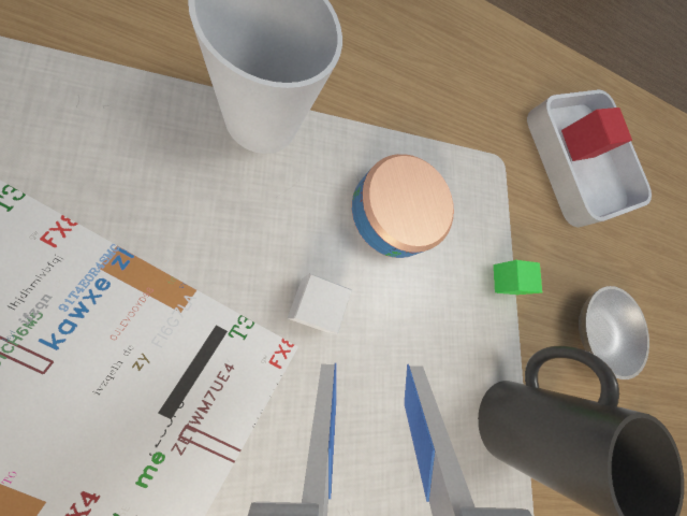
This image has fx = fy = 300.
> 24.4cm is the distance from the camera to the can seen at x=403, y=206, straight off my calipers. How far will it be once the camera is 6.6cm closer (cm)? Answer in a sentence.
It works out to 17.8cm.
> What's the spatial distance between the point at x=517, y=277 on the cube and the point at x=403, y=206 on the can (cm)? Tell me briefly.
13cm
